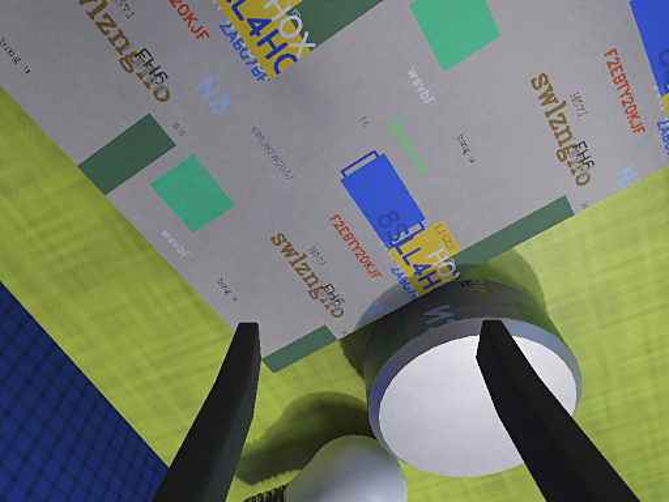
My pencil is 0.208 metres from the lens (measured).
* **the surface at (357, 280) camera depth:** 0.202 metres
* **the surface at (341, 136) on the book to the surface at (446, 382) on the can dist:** 0.099 metres
